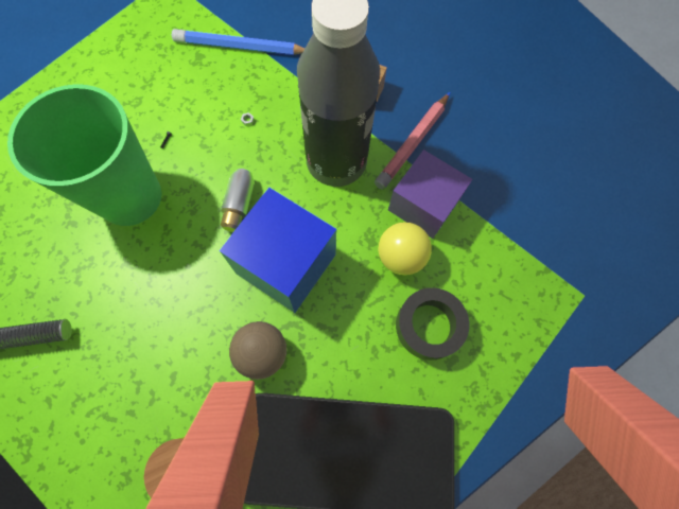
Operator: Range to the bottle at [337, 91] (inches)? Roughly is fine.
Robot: 11 in
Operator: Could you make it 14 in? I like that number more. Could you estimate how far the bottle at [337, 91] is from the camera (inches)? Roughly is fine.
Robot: 11 in
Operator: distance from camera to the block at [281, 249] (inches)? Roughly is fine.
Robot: 12 in
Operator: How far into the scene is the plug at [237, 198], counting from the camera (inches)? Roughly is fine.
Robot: 14 in
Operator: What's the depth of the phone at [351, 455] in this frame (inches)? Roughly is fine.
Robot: 12 in
